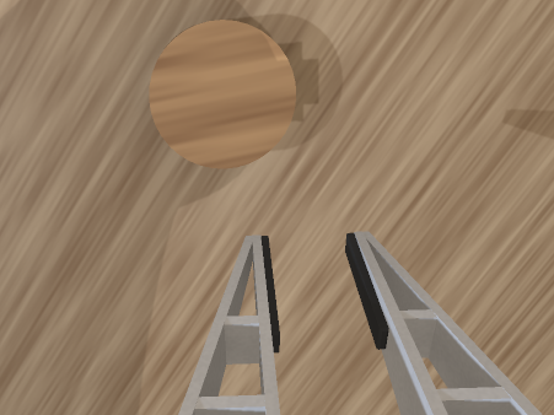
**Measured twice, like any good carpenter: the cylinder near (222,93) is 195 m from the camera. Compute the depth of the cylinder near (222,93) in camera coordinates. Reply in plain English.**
About 195 millimeters, going by the photo. Is 195 m a typo?

